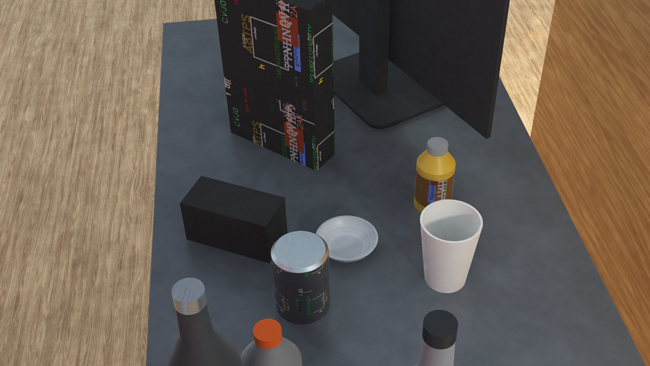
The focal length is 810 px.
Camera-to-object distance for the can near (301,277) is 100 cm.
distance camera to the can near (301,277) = 100 cm
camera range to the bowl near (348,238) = 117.8 cm
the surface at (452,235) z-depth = 110.9 cm
